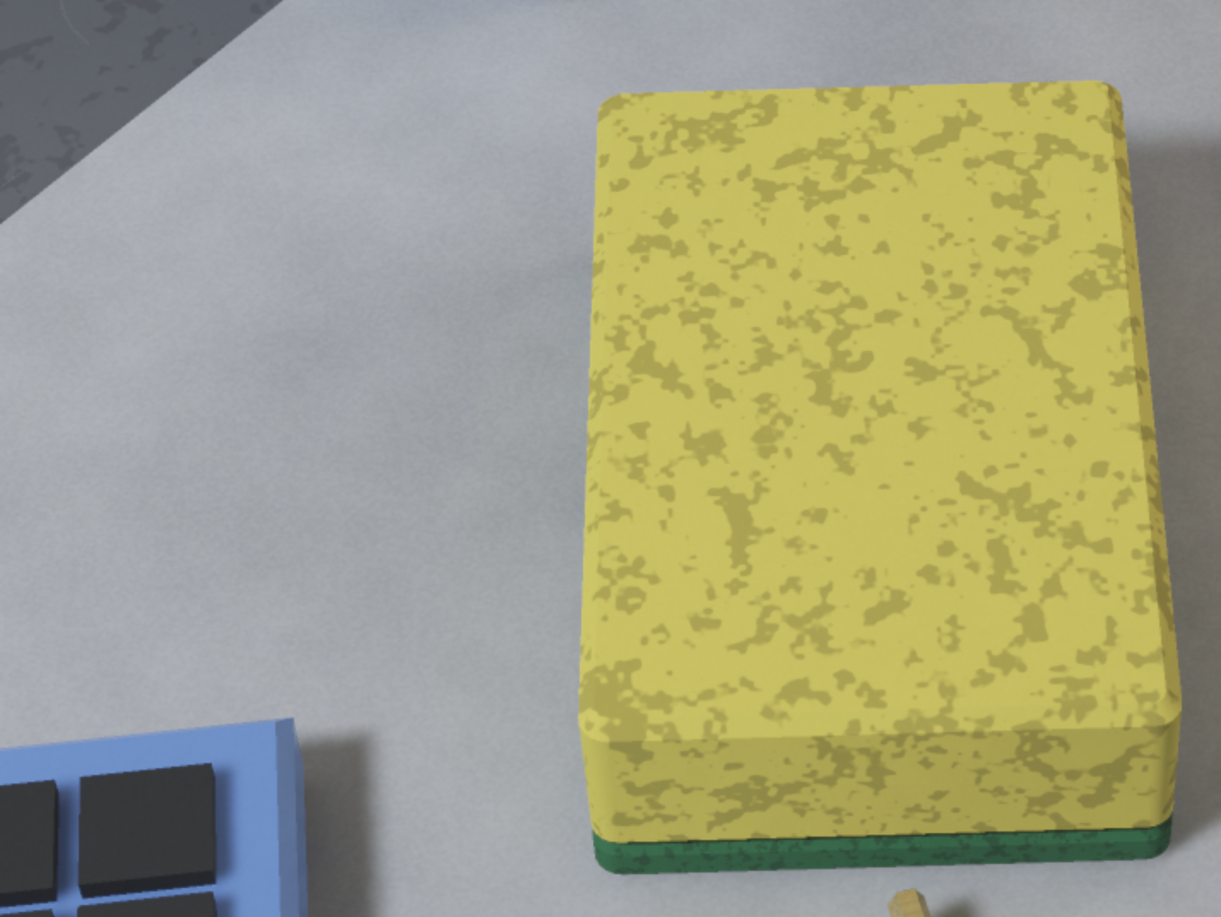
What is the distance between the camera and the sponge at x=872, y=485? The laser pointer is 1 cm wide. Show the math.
Physical size ≈ 7.1 cm
Edge pixels: (587, 484), (1158, 469)
Size in pixels = √((1158 − 587)² + (484 − 469)²) = 571 px
Focal length ≈ 3740 px
Depth = focal length × physical size / size in pixels = 3740 × 7.1 / 571 = 46.5 cm
